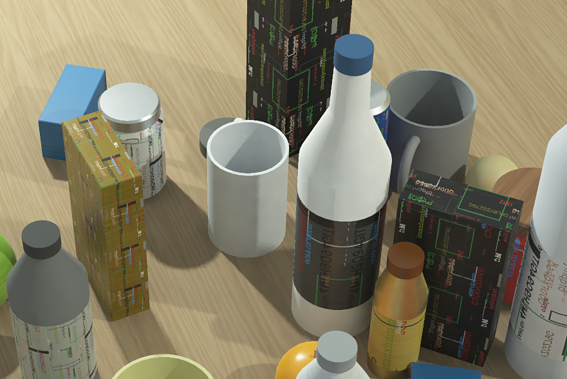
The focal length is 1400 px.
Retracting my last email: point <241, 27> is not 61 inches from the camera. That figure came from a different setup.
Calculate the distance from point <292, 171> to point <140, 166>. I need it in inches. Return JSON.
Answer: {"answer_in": 6}
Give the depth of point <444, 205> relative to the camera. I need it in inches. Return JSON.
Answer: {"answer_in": 44}
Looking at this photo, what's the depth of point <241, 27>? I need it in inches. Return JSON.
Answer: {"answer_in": 62}
